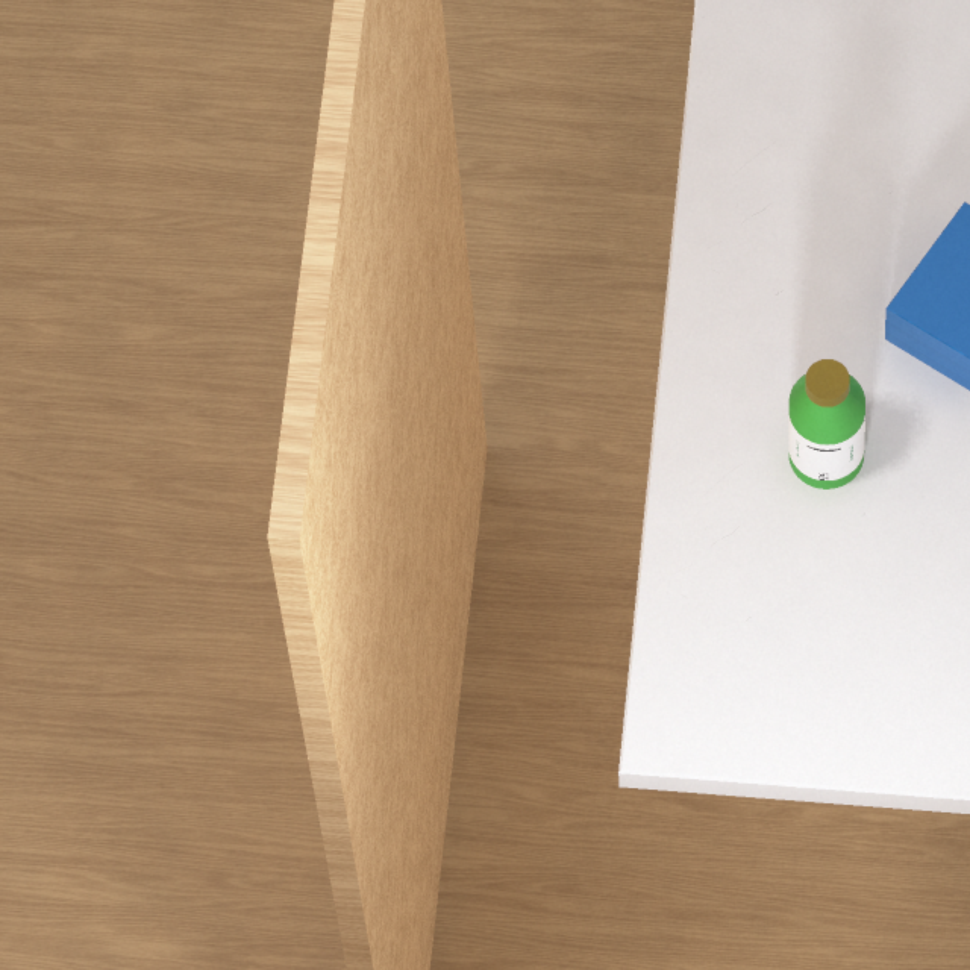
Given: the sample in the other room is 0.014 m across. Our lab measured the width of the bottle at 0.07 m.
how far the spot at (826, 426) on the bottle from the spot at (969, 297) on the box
0.22 m
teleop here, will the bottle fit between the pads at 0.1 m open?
yes
